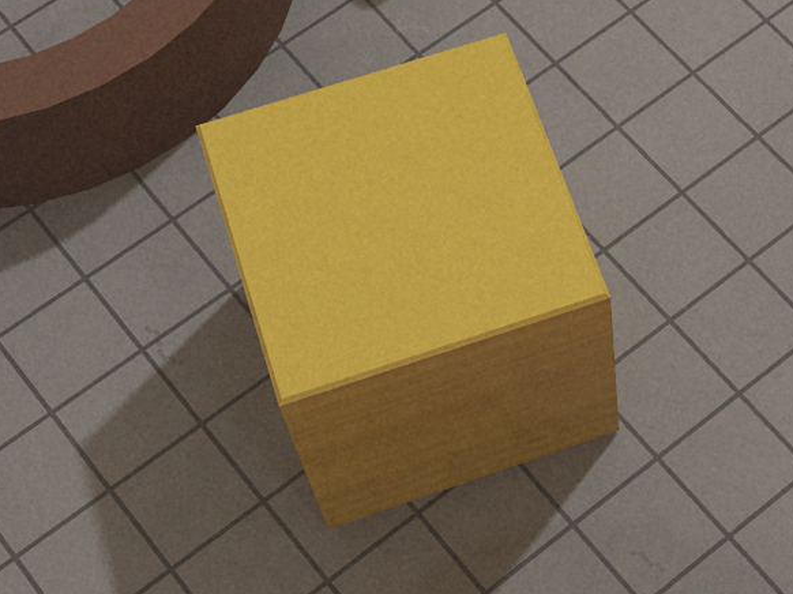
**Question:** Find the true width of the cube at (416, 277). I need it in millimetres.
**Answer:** Approx. 43 millimeters

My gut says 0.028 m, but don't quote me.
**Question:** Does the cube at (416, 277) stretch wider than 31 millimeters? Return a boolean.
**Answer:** True

